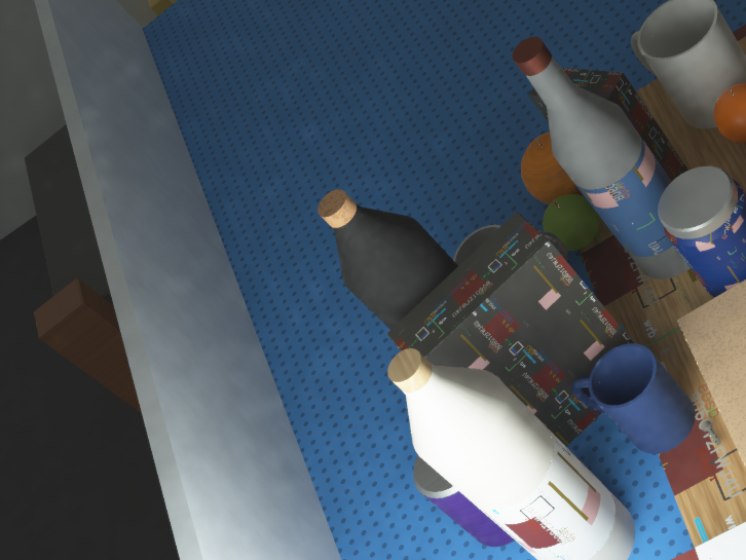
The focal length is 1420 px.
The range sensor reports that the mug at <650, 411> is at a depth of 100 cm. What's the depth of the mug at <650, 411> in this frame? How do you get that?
Distance ~ 100.0 cm, as given
So the depth is 100.0 cm.
